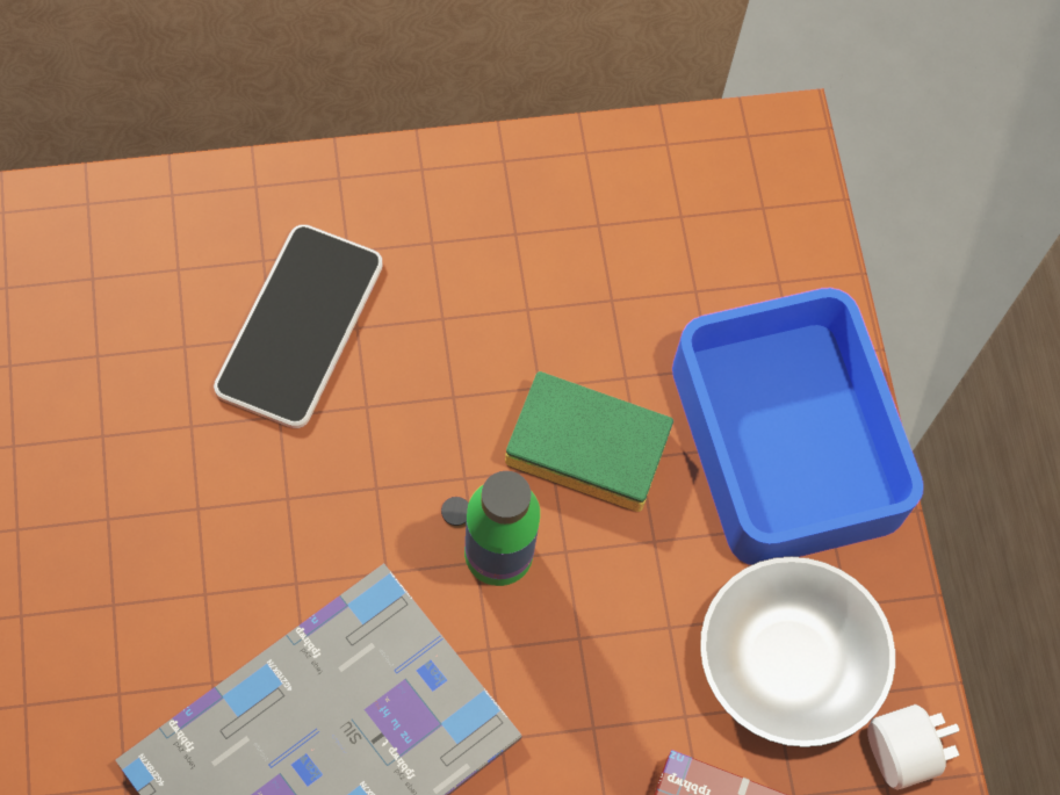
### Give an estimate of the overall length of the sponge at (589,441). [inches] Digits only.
3.8

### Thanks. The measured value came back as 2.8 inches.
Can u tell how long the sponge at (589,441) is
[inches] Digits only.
2.8

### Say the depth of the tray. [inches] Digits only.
36.5

